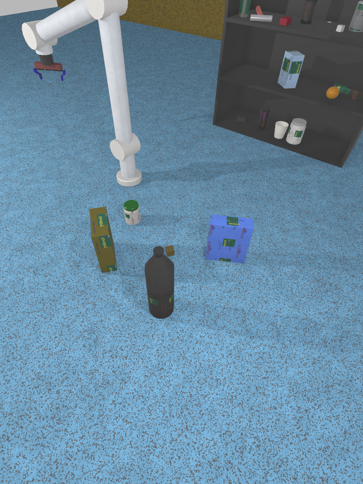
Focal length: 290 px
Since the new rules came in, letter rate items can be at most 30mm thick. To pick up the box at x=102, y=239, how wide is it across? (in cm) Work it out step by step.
Distance from the camera ≈ 99.7 cm
Endpoints: (92, 241), (112, 237)
Size in pixels = sqrt((112 - 92)^2 + (241 - 237)^2) = 20 px
Real size = distance from the camera * size in pixels / focal length = 99.7 * 20 / 290 = 6.9 cm
